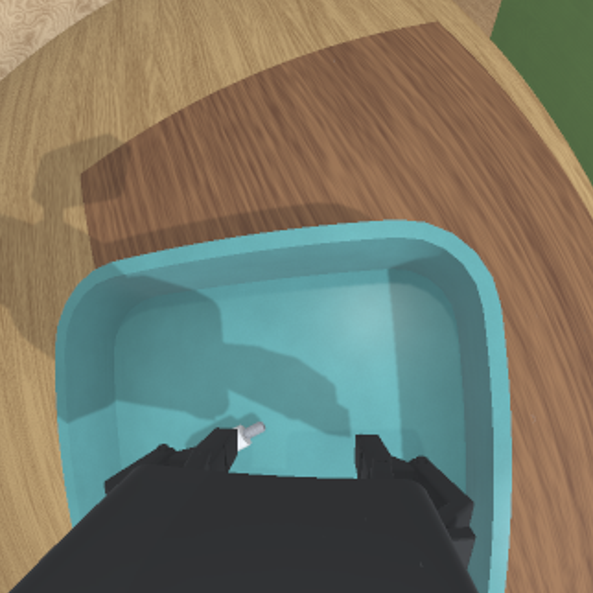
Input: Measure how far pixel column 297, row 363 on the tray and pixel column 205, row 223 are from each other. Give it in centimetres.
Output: 9.9 cm
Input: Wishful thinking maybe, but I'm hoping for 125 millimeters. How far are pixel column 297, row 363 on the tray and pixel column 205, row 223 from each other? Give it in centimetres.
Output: 9.9 cm
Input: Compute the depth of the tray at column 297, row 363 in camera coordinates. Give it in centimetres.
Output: 18.4 cm
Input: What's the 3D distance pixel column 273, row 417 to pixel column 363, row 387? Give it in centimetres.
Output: 4.8 cm
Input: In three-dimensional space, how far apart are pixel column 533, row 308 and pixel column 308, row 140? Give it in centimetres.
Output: 16.1 cm
